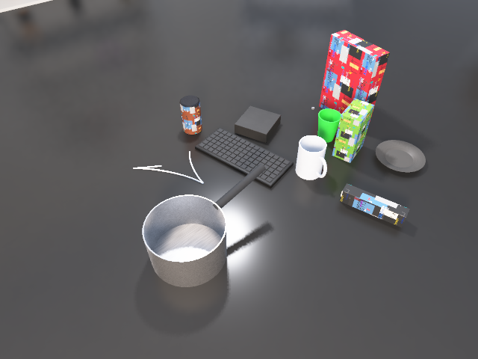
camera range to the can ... 129.2 cm
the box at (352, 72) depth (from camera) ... 126.6 cm
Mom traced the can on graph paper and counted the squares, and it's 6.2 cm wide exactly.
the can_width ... 6.2 cm
